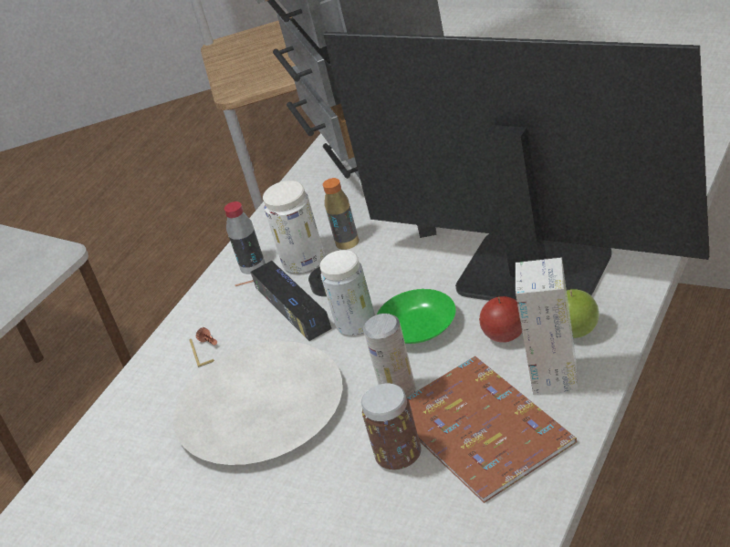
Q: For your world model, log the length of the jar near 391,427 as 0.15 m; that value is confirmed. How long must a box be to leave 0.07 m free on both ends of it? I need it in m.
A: 0.29 m
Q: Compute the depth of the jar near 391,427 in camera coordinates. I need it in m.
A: 2 m
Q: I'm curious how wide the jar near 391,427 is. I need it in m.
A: 0.08 m
